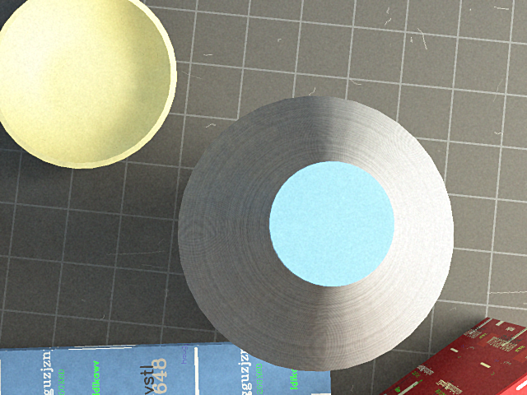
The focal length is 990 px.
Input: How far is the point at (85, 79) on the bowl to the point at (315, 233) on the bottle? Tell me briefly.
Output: About 13.4 inches, straight-line.
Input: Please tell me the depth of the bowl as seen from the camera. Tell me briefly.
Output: I'd say 21.6 inches.
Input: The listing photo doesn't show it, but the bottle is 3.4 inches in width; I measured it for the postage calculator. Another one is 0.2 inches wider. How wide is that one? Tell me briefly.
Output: It works out to 3.6 inches.
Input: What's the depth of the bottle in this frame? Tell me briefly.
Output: That's 9.3 inches.
